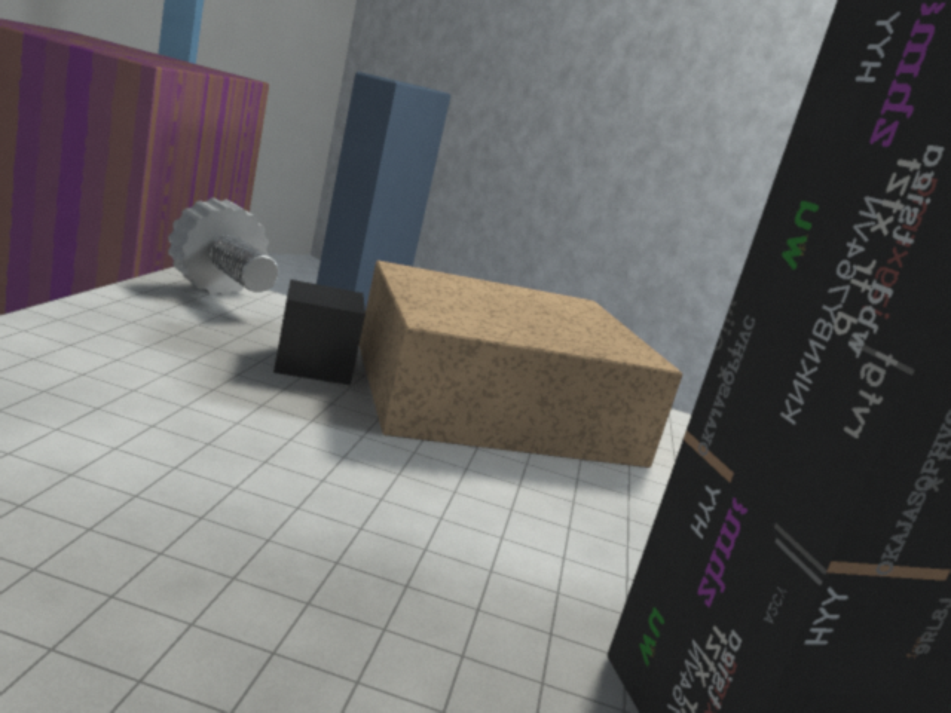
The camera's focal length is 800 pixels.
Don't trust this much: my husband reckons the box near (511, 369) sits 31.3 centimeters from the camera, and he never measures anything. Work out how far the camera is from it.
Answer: 31.4 centimeters
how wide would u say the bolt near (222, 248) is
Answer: 5 centimeters
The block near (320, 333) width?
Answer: 3.3 centimeters
